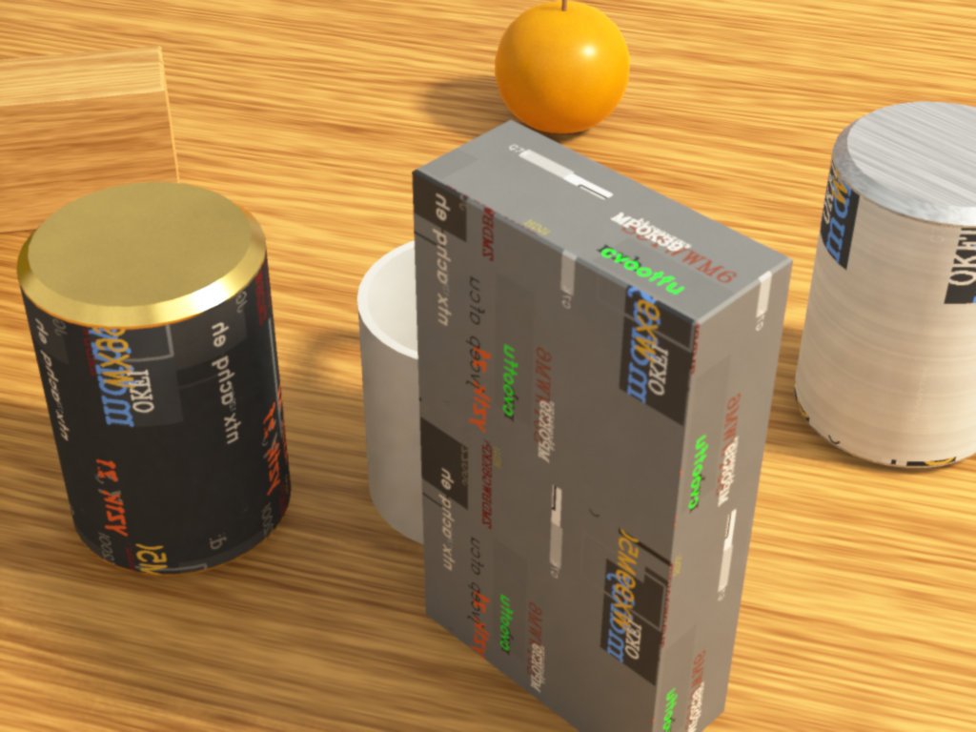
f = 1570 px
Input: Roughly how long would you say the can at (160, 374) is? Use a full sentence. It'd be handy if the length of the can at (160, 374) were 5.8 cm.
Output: Along its longest axis, the can at (160, 374) measures 12.6 cm.
